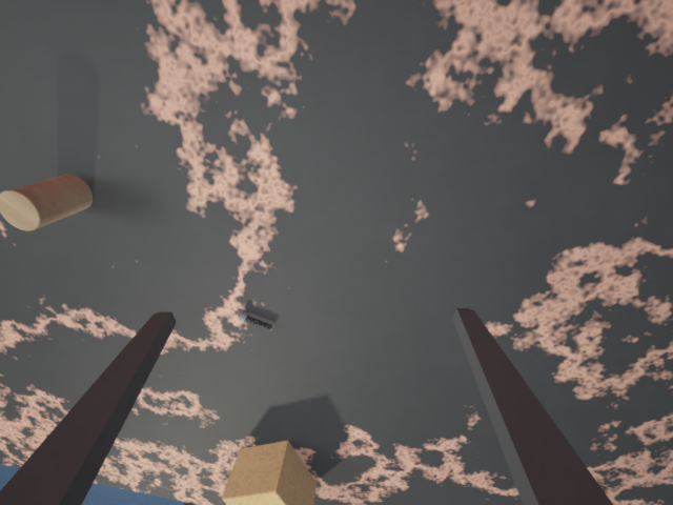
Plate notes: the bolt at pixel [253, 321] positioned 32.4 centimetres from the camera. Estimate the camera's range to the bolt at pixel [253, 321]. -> 32.4 centimetres
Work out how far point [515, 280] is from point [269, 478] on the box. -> Approx. 34.2 centimetres
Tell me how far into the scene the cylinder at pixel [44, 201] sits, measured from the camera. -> Approx. 24.5 centimetres
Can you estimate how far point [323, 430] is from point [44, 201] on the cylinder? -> Approx. 36 centimetres
